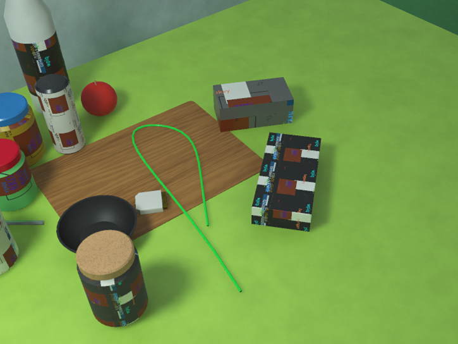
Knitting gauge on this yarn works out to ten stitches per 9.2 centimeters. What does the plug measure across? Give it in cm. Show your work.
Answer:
Depth ≈ 83.5 cm
Opposite edges: (136, 204), (166, 200)
Apparent size = √((166 - 136)² + (204 - 200)²) = 30 px
Focal length ≈ 530 px
Real size = depth · apparent size / focal length = 83.5 · 30 / 530 = 4.7 cm
